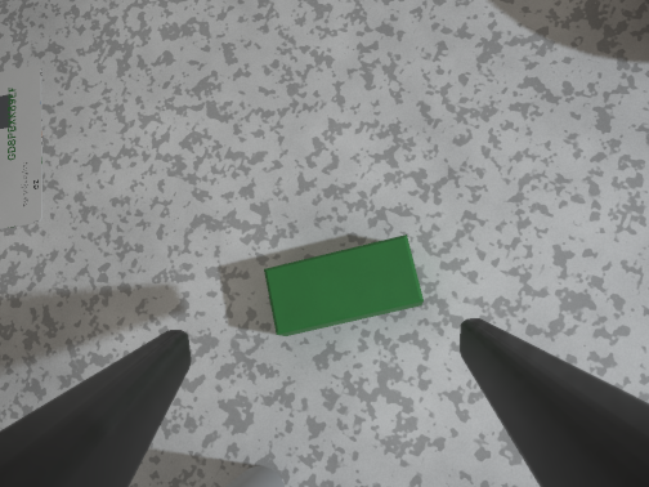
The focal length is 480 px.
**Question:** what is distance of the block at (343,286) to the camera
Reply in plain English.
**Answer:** It's 18.8cm away.

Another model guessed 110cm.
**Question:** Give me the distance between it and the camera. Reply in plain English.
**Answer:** Roughly 18.8cm.

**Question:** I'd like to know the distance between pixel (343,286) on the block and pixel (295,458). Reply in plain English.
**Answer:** It's about 7.5cm.

